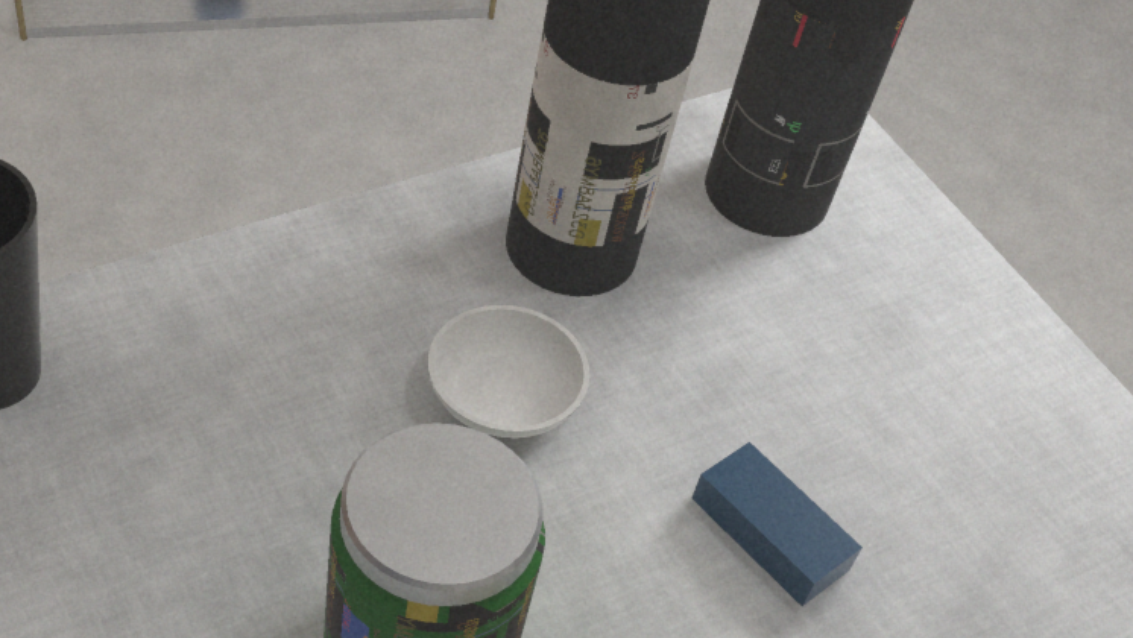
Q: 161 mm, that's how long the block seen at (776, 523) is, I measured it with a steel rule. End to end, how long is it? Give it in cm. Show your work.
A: Actual size ~ 16.1 cm (your figure)
There's nothing to calculate: the length is 16.1 cm.
